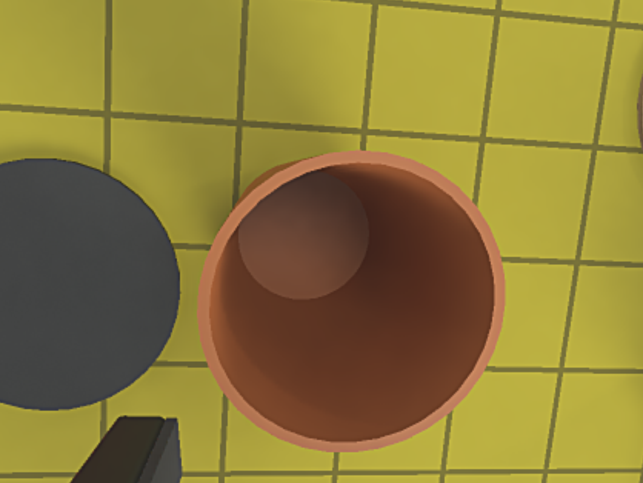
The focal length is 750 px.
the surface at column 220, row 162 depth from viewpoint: 281mm
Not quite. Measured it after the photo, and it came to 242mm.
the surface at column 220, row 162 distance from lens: 242mm
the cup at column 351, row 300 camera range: 241mm
